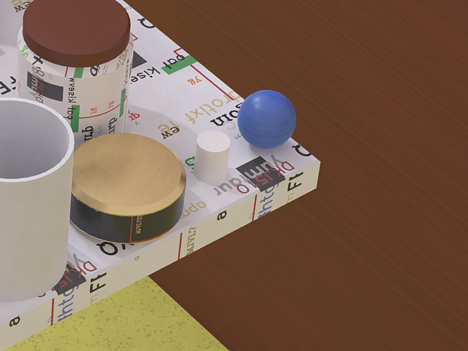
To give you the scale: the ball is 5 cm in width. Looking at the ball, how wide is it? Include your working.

True size = 5.0 cm (given)
So the width is 5.0 cm.
